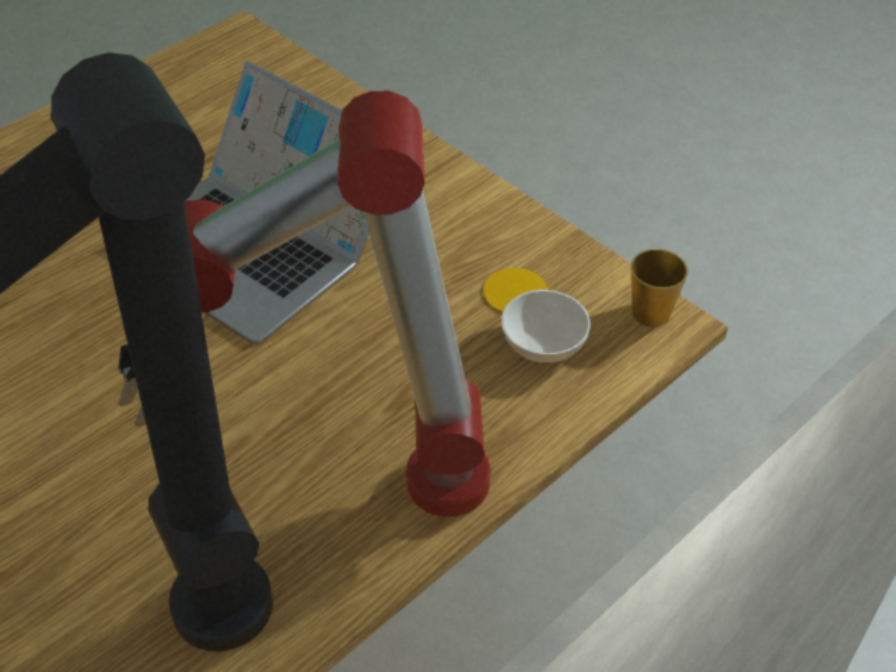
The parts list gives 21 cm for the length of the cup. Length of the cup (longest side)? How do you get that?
Real span ~ 21.0 cm (given)
Answer: 21.0 cm
